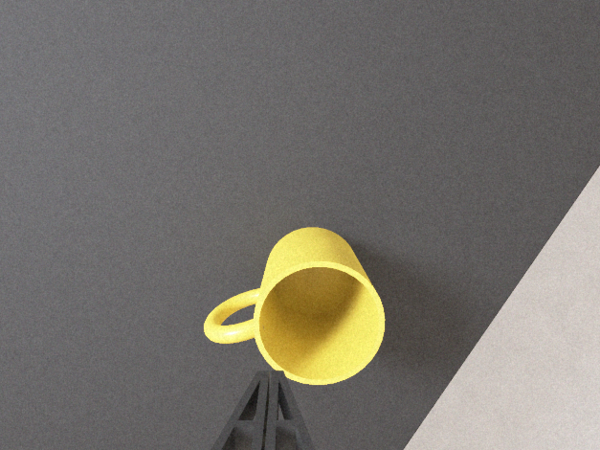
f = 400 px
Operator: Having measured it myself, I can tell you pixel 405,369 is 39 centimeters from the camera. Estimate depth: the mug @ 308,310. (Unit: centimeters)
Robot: Depth: 37.3 centimeters.
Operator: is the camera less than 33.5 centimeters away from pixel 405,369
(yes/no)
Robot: no
